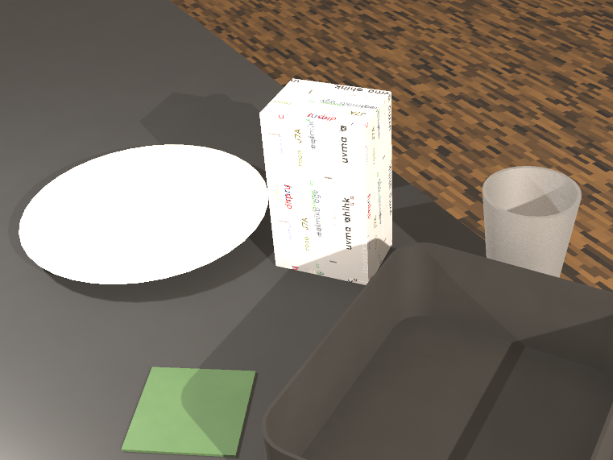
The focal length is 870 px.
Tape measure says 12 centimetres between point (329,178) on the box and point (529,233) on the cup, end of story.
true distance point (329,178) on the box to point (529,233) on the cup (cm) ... 12
